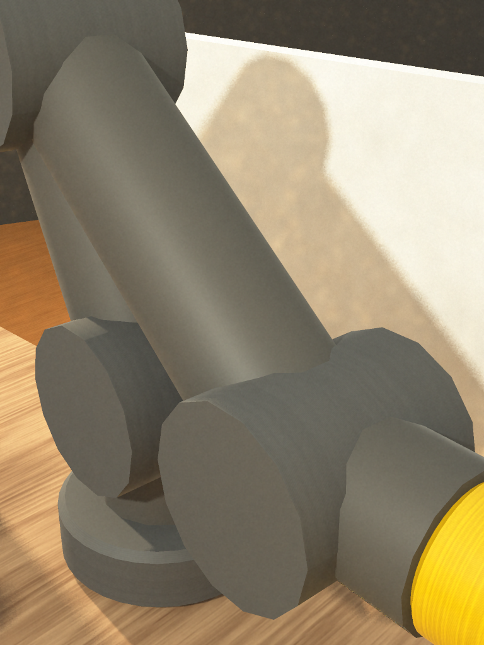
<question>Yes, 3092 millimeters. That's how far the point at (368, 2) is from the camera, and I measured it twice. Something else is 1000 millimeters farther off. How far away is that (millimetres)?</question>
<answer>4092</answer>
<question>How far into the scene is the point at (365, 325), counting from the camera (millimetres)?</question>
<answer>499</answer>
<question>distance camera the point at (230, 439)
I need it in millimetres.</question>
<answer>251</answer>
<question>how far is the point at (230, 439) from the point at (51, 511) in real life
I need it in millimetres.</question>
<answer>187</answer>
